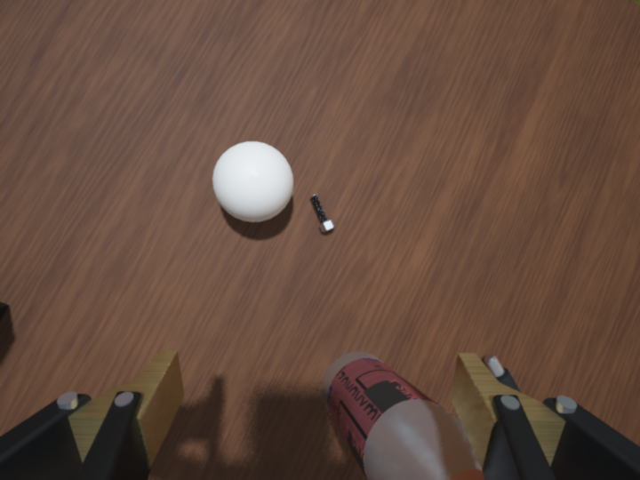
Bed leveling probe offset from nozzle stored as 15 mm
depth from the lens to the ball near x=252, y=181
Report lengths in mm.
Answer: 181 mm
